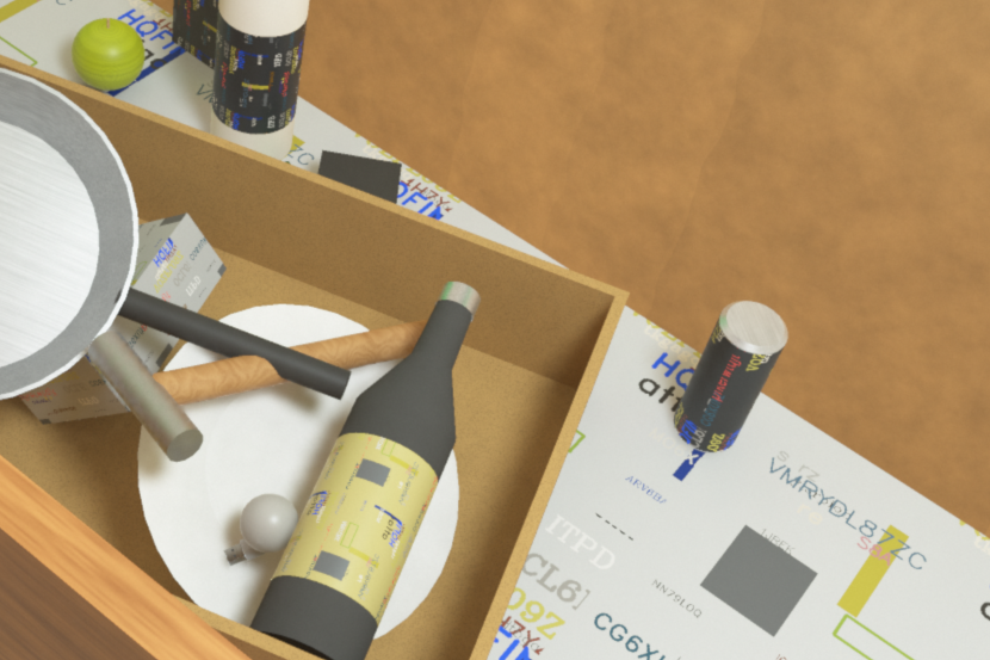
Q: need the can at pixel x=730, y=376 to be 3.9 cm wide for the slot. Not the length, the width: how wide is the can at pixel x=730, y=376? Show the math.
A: Distance ≈ 115.2 cm
Edges: (699, 362), (760, 392)
Span in the image = √((760 − 699)² + (392 − 362)²) = 68 px
Focal length ≈ 1500 px
Real span = distance × span in the image / focal length = 115.2 × 68 / 1500 = 5.2 cm
